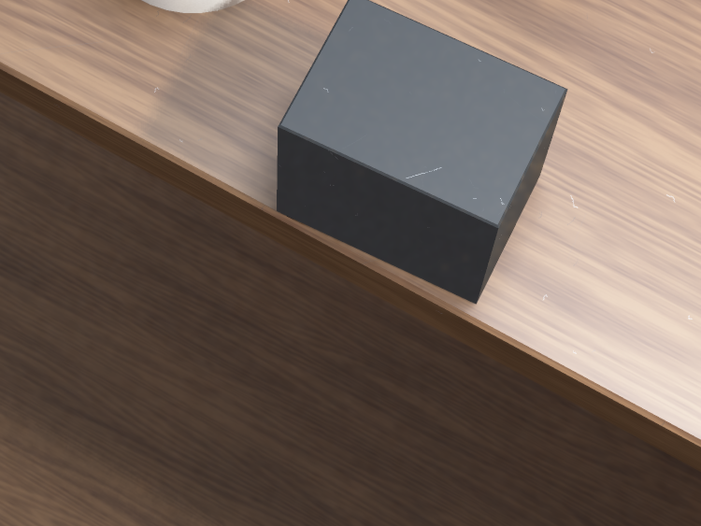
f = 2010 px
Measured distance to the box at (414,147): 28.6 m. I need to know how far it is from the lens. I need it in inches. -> I think there's been a mix-up: it looks like 28.6 inches, not 28.6 m.
